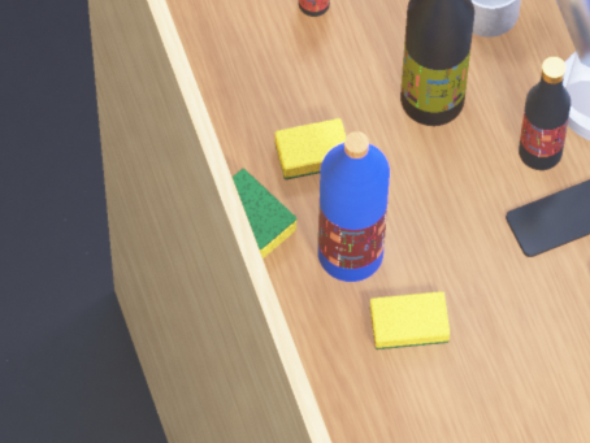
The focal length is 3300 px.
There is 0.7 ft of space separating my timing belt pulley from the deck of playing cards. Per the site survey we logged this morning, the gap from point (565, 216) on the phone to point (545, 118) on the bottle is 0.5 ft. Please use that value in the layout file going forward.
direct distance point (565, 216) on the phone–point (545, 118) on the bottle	0.5 ft
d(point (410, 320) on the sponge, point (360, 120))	1 ft
